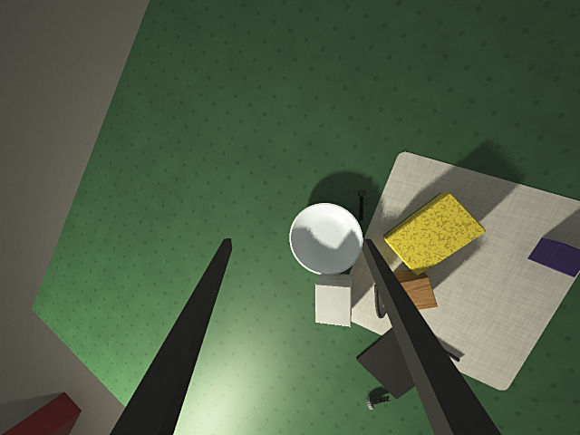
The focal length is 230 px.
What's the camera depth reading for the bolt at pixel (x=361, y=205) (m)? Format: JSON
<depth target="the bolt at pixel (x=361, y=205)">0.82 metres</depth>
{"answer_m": 0.82}
